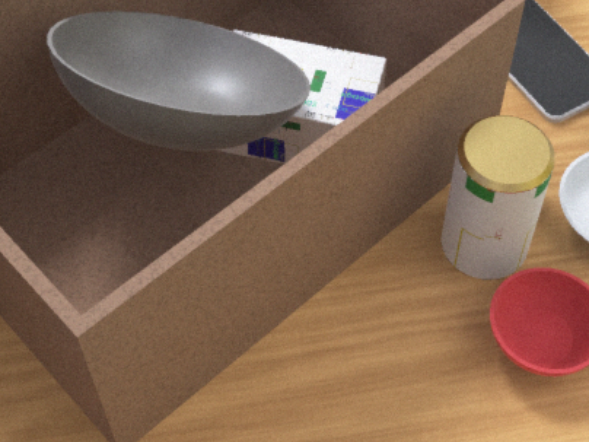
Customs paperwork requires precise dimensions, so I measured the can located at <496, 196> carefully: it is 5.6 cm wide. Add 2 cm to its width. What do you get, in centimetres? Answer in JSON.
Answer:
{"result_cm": 7.6}
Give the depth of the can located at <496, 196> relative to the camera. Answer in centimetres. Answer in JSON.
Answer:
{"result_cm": 64.3}
